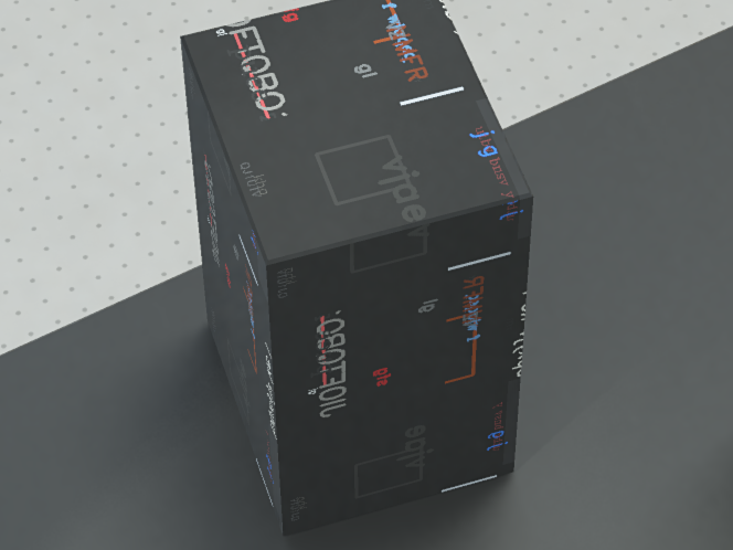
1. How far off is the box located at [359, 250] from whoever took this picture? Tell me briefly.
Measured from the camera, the box located at [359, 250] is 61.2 centimetres away.
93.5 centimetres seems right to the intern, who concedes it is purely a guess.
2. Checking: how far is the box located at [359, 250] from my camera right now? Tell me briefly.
The range from the camera to the box located at [359, 250] is 61.2 centimetres.
